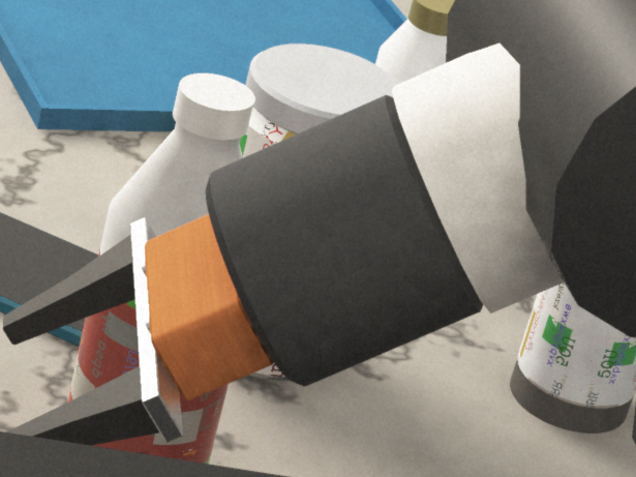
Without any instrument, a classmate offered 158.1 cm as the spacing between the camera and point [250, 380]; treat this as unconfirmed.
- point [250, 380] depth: 113.8 cm.
